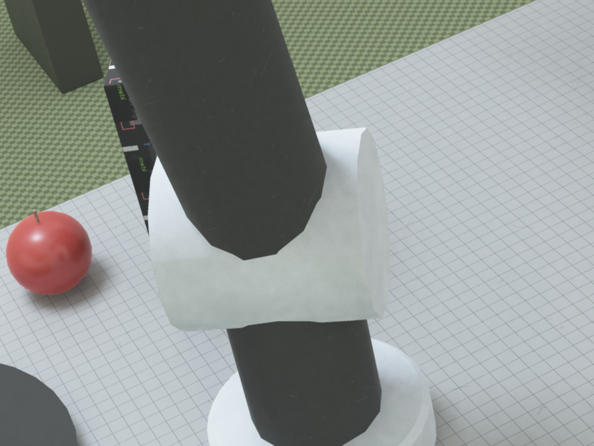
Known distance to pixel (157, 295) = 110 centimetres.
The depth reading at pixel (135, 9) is 65.3 centimetres.
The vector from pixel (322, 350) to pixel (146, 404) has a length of 19.3 centimetres.
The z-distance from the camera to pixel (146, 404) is 101.2 centimetres.
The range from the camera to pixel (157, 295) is 110 centimetres.
